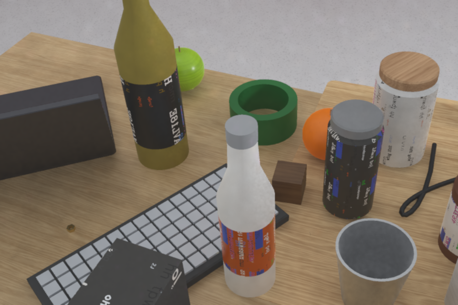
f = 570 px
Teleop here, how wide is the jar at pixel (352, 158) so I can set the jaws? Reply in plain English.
2.5 inches, roughly.
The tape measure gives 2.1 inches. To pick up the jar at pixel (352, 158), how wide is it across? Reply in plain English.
2.1 inches
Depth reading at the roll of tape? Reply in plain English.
30.5 inches from the camera.
